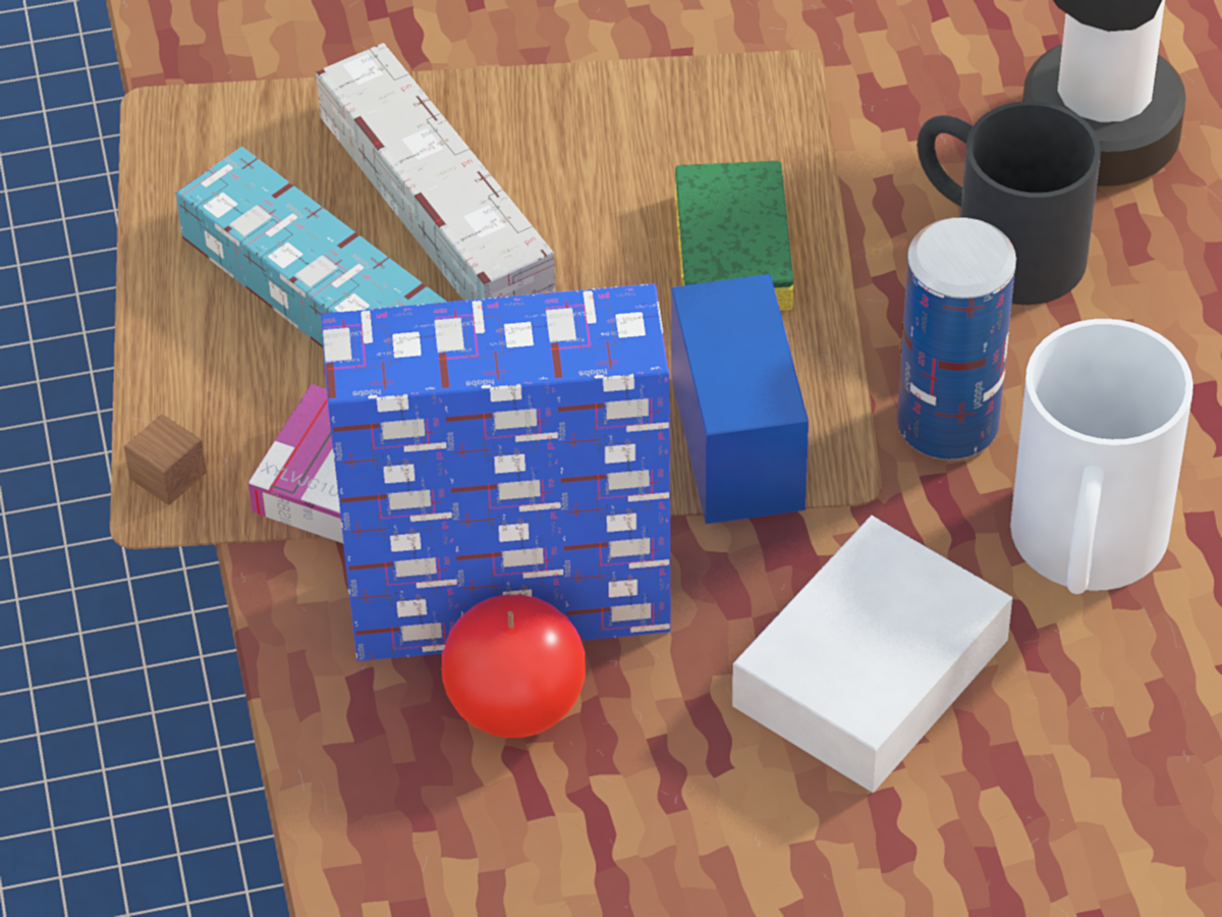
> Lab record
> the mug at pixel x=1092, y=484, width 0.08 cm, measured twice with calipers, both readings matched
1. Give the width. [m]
It looks closer to 0.08 m, so I'd double-check that 0.08 cm.
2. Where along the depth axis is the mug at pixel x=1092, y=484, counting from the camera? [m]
Maybe 1.8 m.
